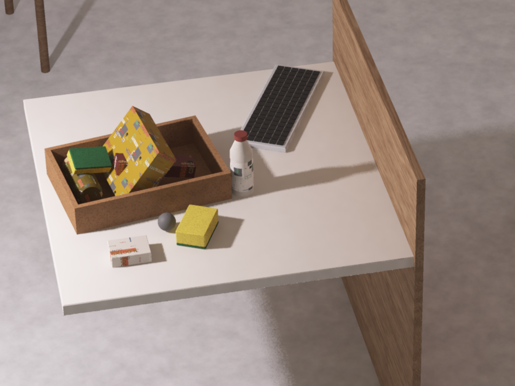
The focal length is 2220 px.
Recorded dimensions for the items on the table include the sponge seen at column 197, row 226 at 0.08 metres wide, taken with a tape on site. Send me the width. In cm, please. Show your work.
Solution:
Physical size = 8.0 cm (as stated)
Answer: 8.0 cm
